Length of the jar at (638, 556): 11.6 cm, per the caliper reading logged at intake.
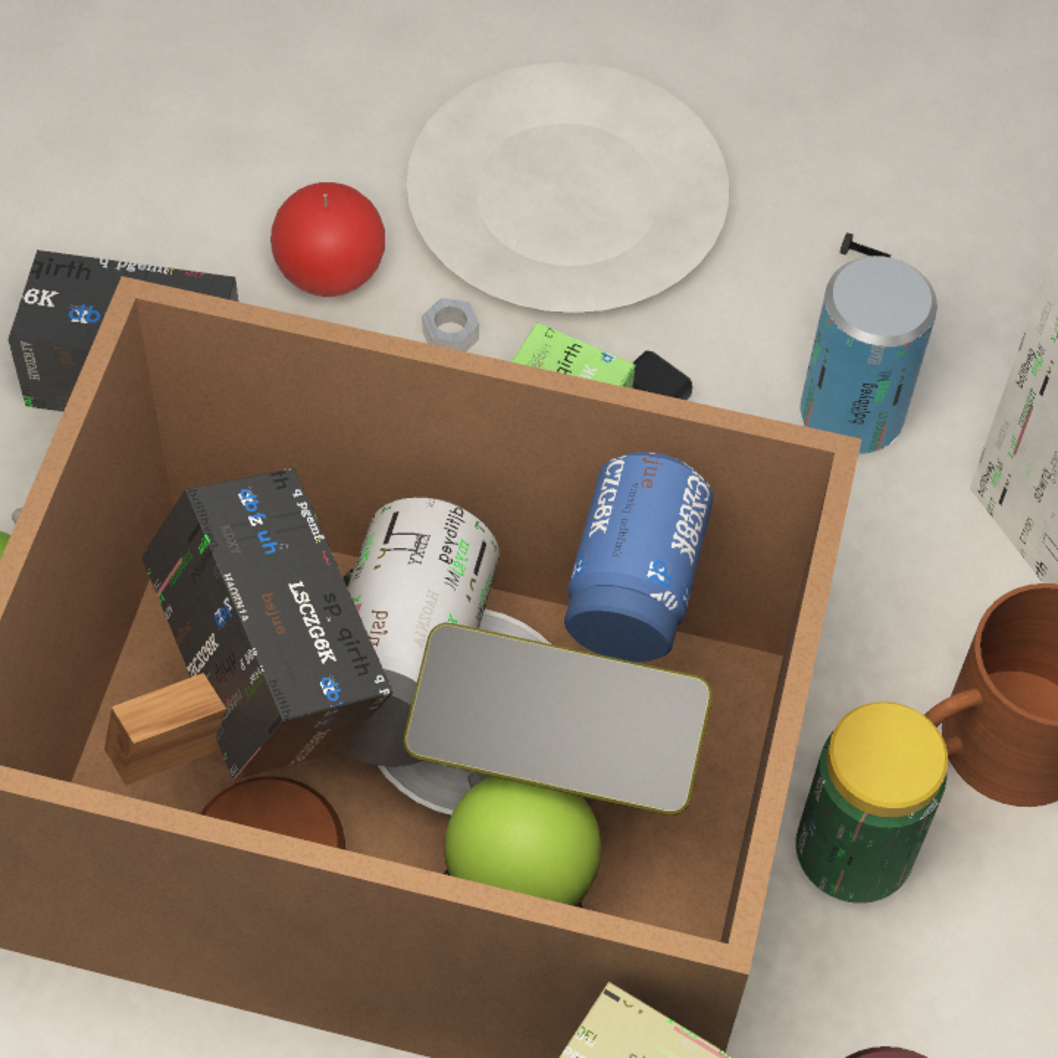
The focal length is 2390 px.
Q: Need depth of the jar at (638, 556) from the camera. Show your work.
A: Real span: about 11.6 cm (as stated)
Opposite edges: (612, 656), (663, 455)
Span in pixels = sqrt((663 - 612)^2 + (656 - 455)^2) = 207 px
Depth = focal length * real span / span in pixels = 2390 * 11.6 / 207 = 133.9 cm
